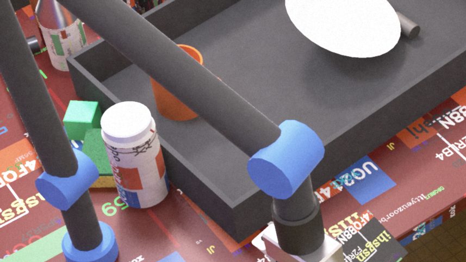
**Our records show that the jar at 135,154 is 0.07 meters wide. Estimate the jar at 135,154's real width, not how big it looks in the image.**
0.07 meters

